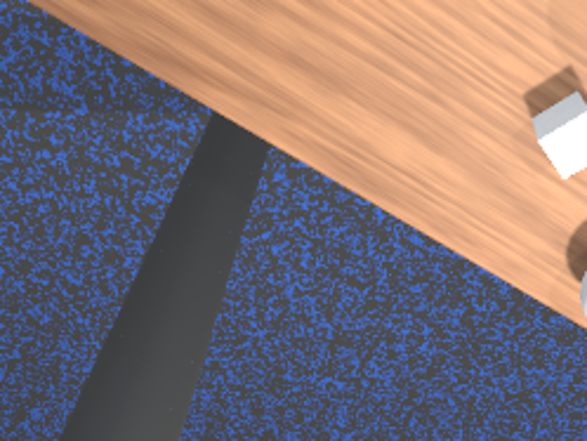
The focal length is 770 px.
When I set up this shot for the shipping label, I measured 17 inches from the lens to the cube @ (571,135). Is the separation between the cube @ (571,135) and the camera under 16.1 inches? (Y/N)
N.
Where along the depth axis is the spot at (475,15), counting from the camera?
17.1 inches.
